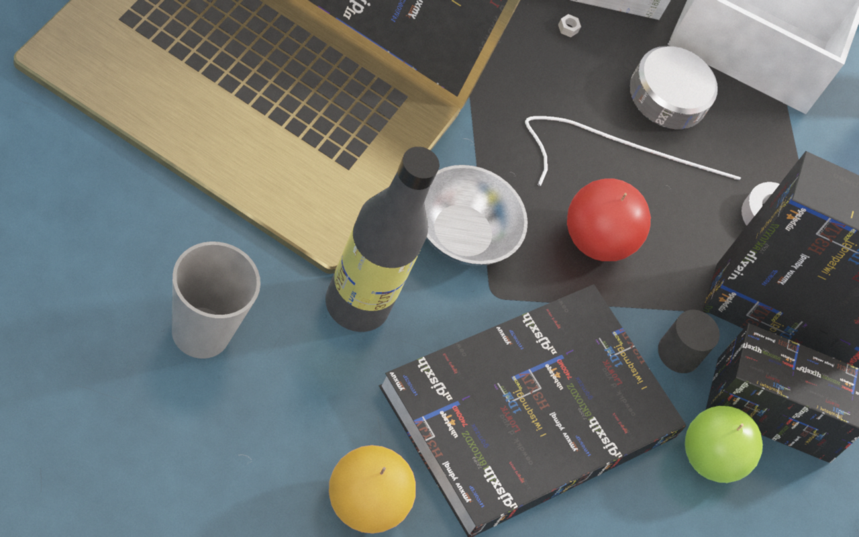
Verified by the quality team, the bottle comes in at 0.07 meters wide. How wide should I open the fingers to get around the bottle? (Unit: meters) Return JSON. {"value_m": 0.07}
